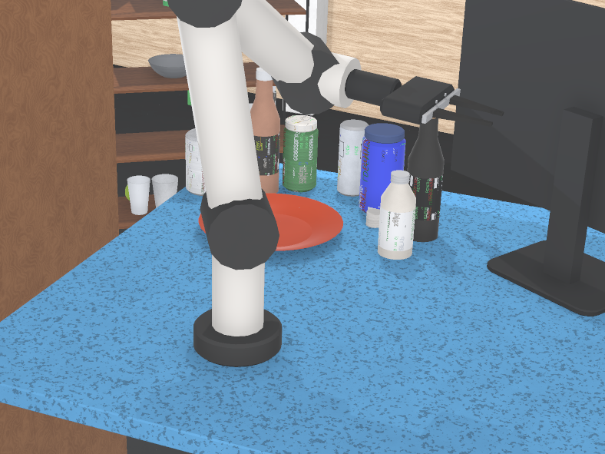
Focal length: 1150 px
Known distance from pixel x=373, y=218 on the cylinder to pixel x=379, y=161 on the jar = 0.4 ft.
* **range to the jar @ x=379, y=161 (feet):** 8
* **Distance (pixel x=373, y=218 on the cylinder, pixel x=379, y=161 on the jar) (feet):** 0.4
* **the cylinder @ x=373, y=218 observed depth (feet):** 8
